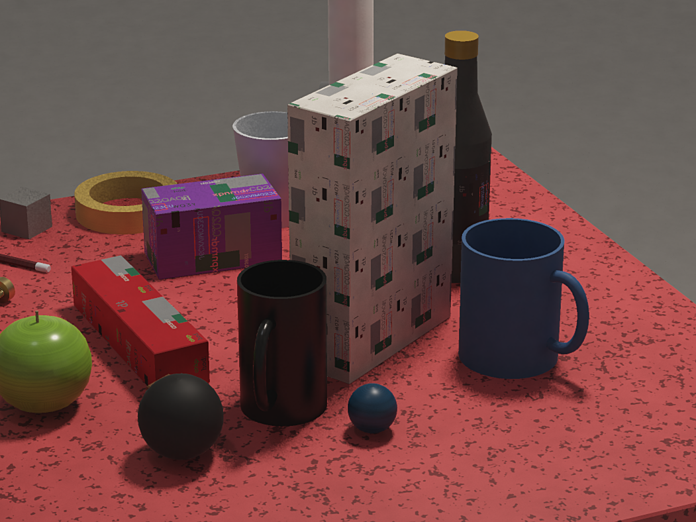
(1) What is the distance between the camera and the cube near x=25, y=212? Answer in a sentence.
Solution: The range from the camera to the cube near x=25, y=212 is 5.9 feet.
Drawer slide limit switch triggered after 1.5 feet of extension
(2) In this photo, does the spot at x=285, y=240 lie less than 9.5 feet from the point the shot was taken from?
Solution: yes
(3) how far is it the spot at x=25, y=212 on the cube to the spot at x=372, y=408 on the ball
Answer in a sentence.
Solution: A string stretched from the spot at x=25, y=212 on the cube to the spot at x=372, y=408 on the ball would measure 1.7 feet.
